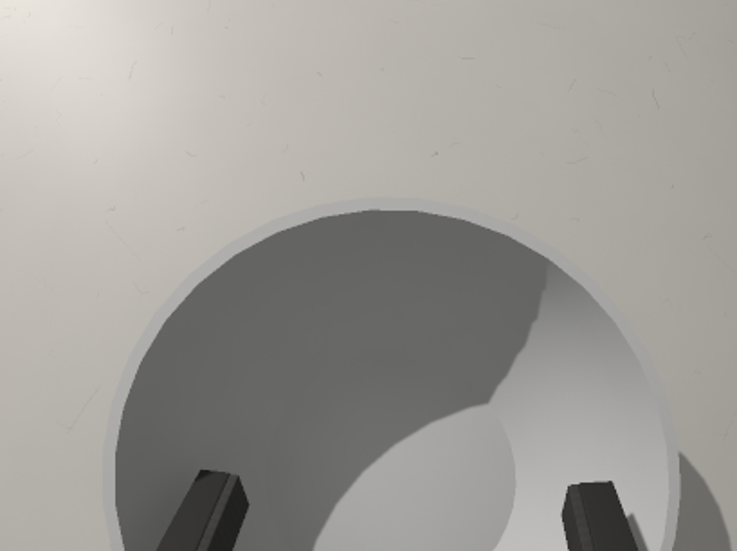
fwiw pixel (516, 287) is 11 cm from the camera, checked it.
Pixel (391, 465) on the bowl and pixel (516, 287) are 5.2 cm apart.
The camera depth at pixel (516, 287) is 11 cm.
